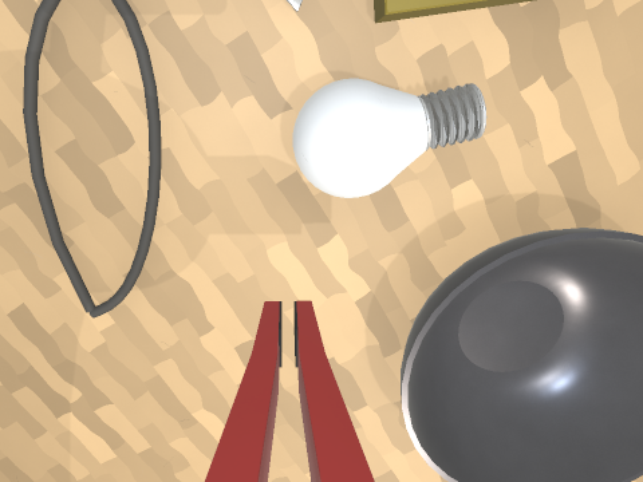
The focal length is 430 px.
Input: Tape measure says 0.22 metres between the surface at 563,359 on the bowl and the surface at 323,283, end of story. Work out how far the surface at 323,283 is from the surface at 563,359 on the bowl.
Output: 0.22 metres
